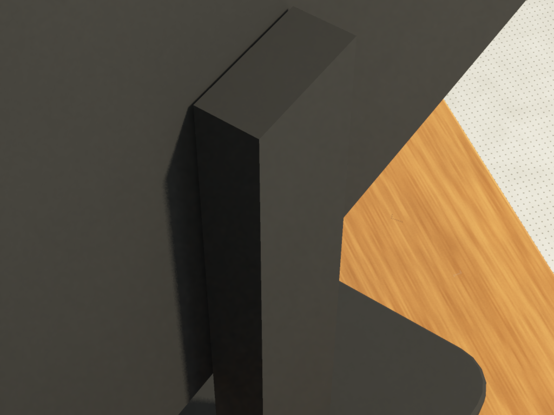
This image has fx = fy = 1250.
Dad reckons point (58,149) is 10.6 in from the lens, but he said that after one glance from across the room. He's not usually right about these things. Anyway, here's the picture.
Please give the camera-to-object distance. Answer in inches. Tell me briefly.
13.2 in from the camera.
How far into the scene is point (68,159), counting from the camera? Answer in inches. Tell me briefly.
Approximately 13.5 in.
